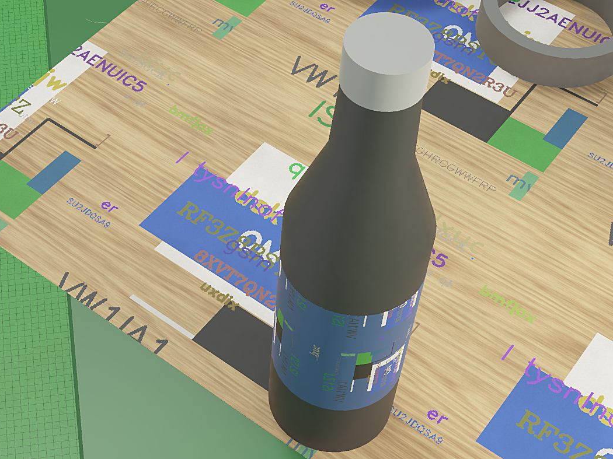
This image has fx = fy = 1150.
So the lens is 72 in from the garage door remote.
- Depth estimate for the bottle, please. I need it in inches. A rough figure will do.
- 17 in.
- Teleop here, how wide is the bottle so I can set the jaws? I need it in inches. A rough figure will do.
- 2 in.
